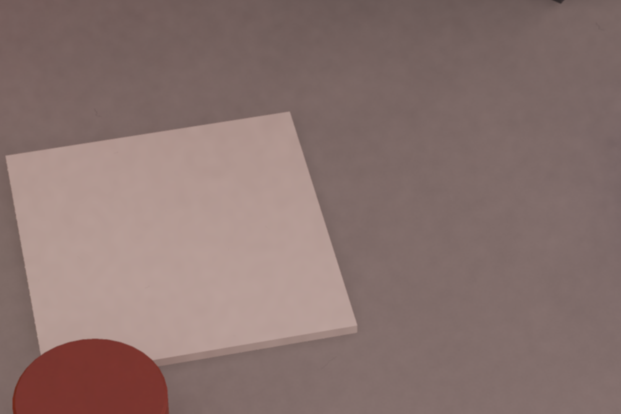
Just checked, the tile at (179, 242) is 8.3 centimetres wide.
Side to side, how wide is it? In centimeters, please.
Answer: 8.3
